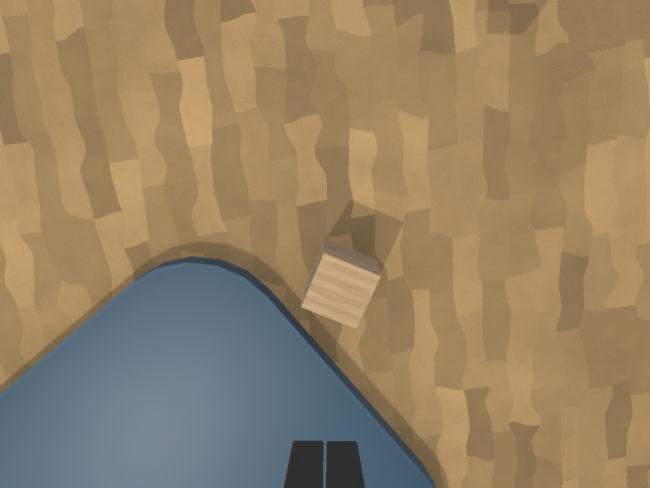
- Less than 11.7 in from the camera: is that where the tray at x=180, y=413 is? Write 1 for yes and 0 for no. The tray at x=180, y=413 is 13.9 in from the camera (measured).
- 0
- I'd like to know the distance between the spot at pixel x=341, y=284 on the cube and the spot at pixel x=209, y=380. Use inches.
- 4.5 in
